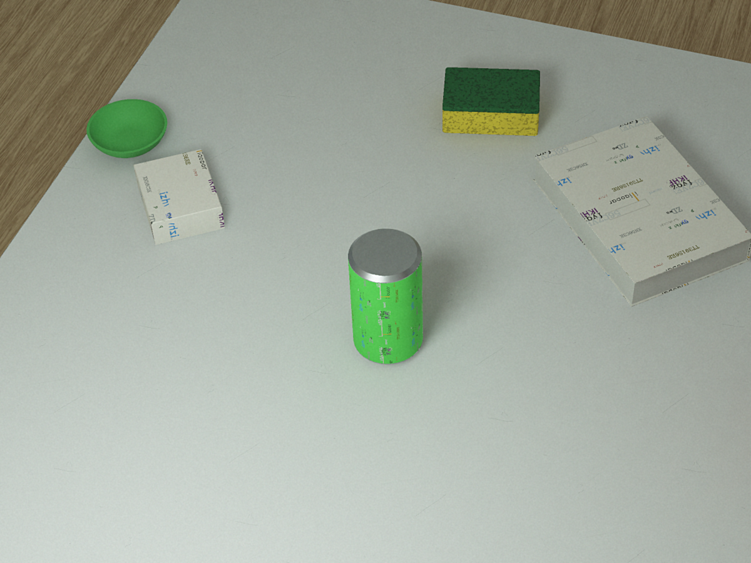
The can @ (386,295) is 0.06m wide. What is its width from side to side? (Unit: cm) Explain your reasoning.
Physical size = 6.0 cm (given)
There's nothing to calculate: the width is 6.0 cm.
